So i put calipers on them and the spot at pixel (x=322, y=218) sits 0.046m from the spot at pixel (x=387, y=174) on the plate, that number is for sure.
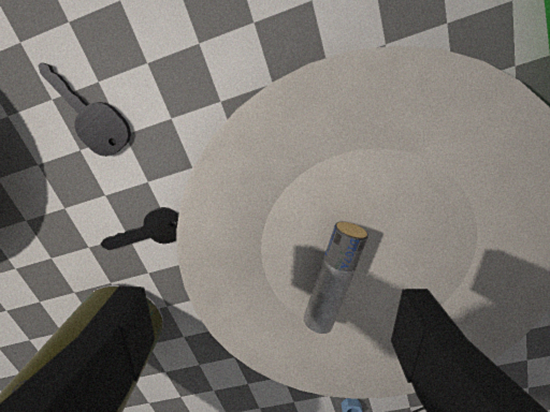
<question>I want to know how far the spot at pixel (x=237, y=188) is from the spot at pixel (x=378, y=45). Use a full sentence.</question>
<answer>From the spot at pixel (x=237, y=188) to the spot at pixel (x=378, y=45) it is 0.106m.</answer>
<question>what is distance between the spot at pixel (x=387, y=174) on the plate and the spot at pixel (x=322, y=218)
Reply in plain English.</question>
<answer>Straight-line distance, the spot at pixel (x=387, y=174) on the plate to the spot at pixel (x=322, y=218): 0.046m.</answer>
